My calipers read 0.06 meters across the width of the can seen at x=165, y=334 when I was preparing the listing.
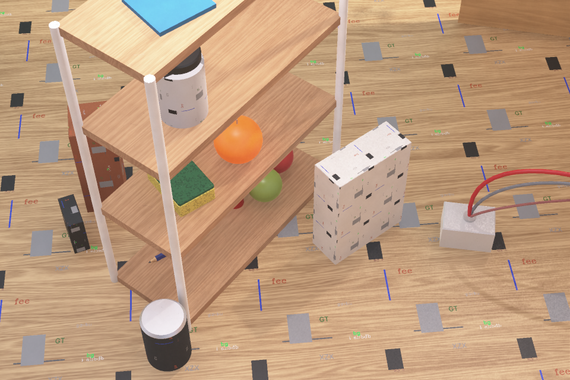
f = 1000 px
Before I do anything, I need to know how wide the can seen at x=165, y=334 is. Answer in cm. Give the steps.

True size ≈ 6.0 cm (your figure)
Answer: 6.0 cm
